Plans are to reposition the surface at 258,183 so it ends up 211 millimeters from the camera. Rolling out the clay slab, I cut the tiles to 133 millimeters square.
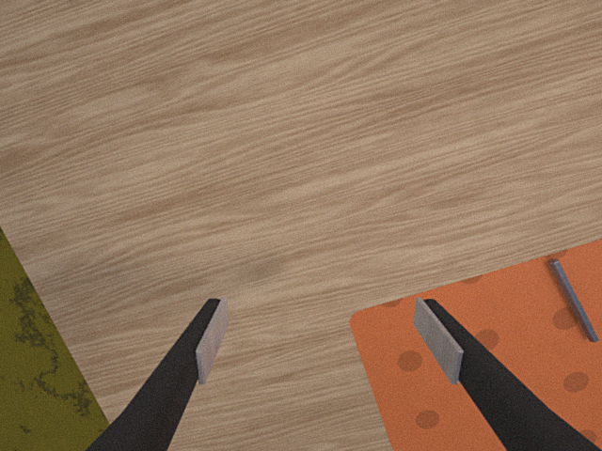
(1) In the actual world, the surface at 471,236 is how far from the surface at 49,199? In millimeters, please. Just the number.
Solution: 287
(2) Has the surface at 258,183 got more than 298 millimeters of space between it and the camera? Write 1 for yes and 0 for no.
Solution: 0
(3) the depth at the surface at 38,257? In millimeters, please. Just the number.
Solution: 216
